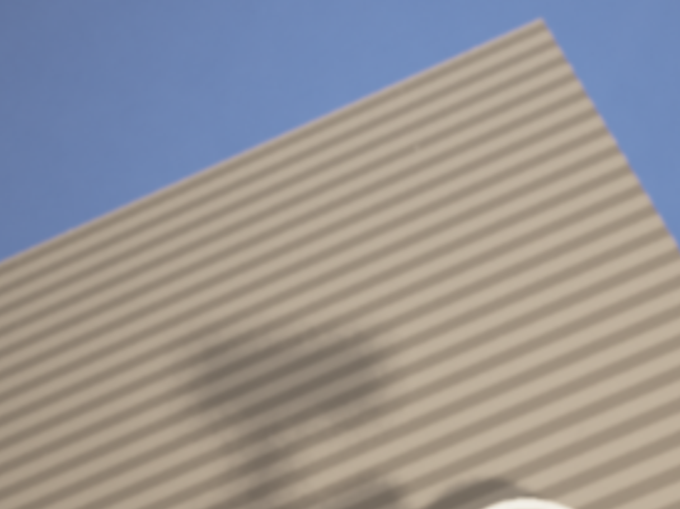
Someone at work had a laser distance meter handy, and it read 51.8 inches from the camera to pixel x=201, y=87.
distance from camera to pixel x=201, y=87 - 51.8 inches.
